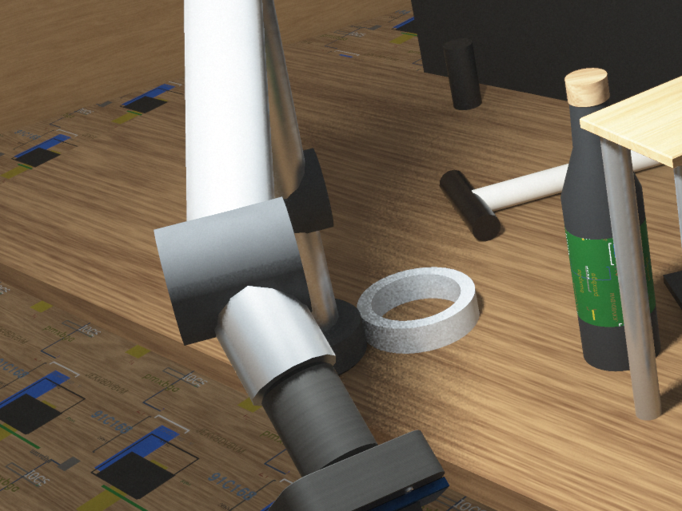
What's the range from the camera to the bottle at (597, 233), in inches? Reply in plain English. Somewhere near 44.6 inches.
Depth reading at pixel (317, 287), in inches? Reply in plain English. It's about 48.8 inches away.
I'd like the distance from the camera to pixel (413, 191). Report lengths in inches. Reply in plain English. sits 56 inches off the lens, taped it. It's 56 inches, as stated.
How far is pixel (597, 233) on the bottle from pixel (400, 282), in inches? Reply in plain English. I get 9 inches.
